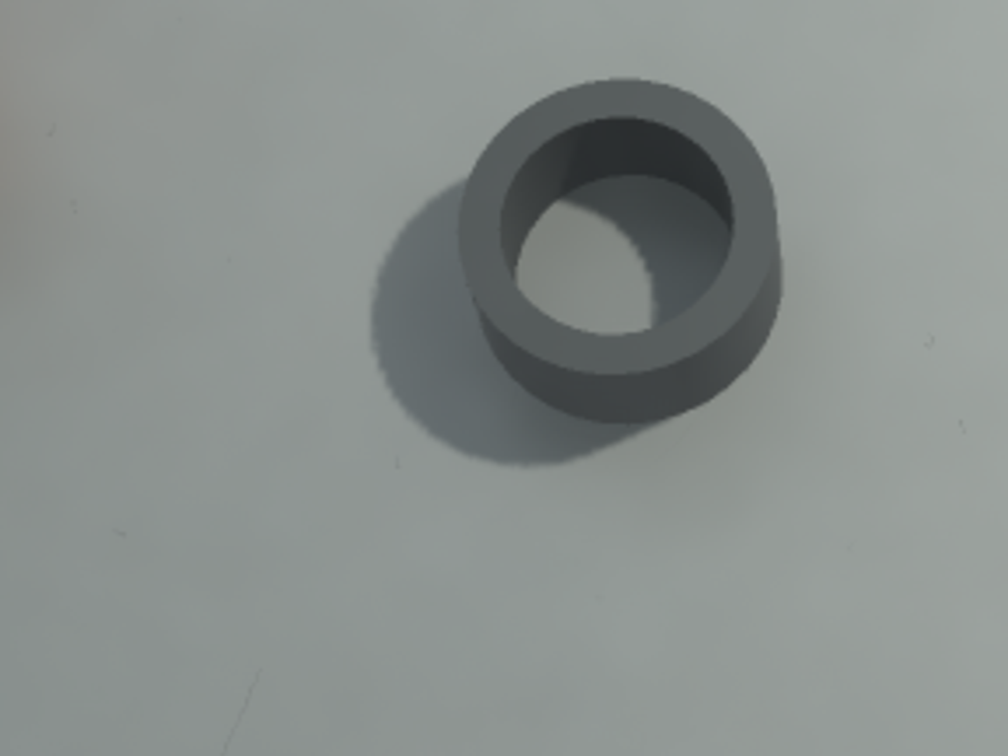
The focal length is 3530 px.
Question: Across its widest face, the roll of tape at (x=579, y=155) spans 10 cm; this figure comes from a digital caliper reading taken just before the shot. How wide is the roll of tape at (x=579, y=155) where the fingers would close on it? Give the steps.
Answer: True size ≈ 10.0 cm (as stated)
No estimate is needed, so the answer is 10.0 cm.
